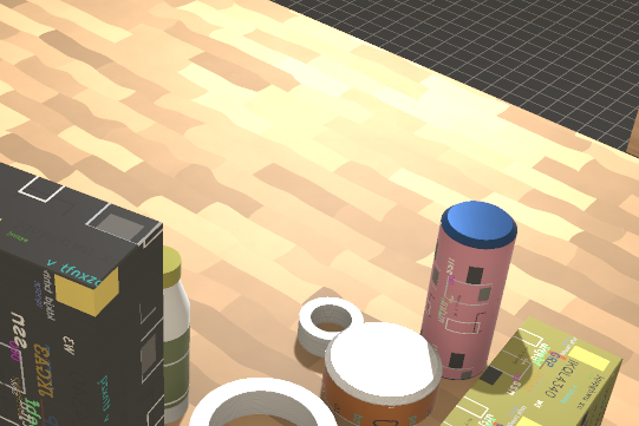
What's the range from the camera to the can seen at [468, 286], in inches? 31.9 in
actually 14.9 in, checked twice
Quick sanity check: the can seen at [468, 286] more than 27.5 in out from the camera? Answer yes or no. no
